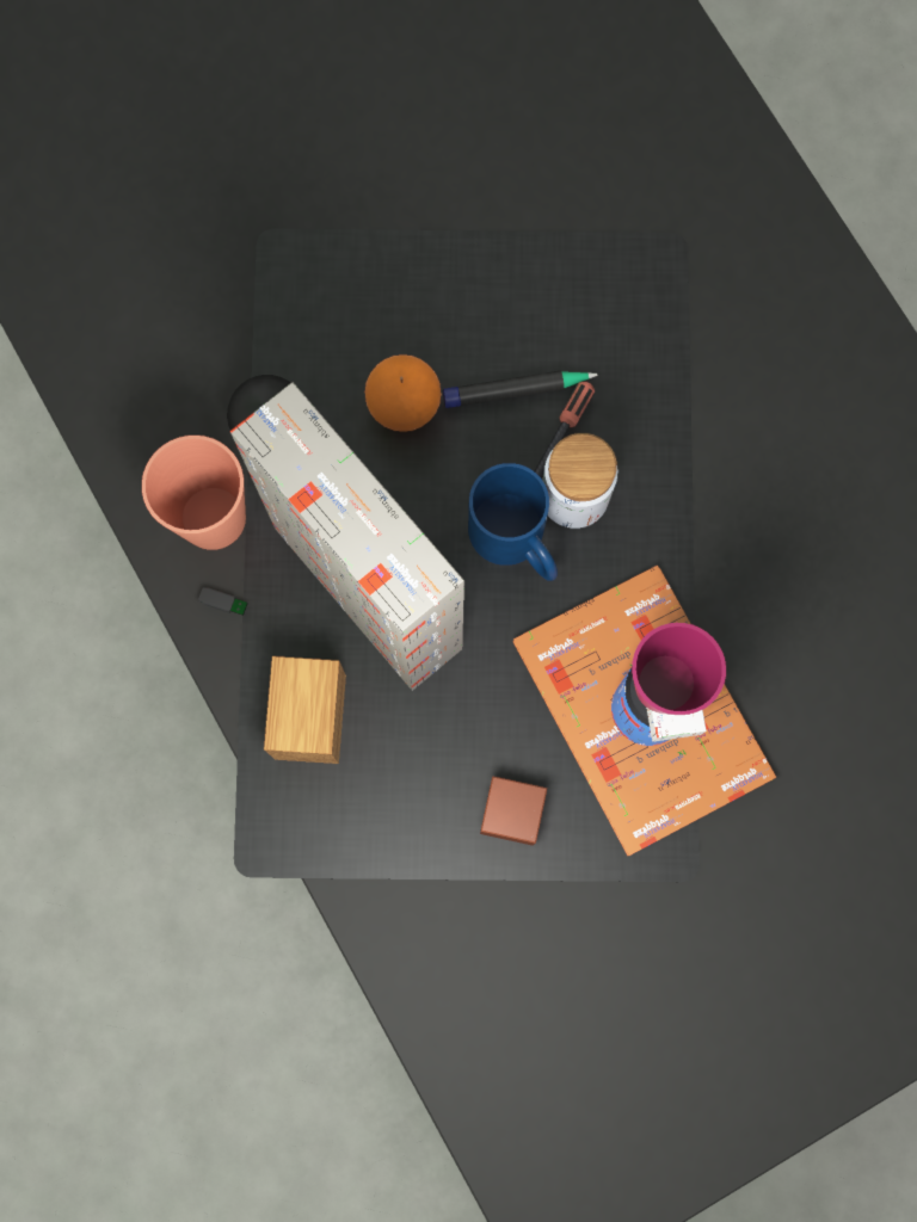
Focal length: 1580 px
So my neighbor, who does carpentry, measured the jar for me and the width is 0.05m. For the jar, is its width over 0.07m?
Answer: no
